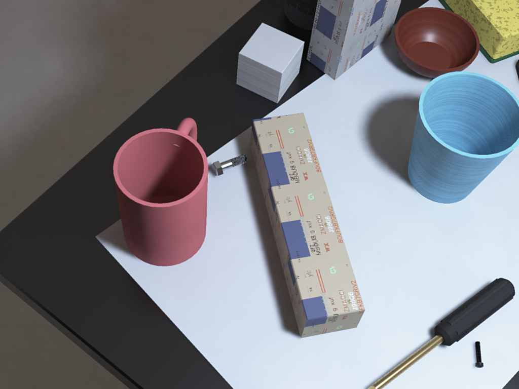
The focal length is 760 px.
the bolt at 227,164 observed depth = 664 millimeters
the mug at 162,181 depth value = 631 millimeters
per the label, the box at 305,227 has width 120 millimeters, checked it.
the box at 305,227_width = 120 millimeters
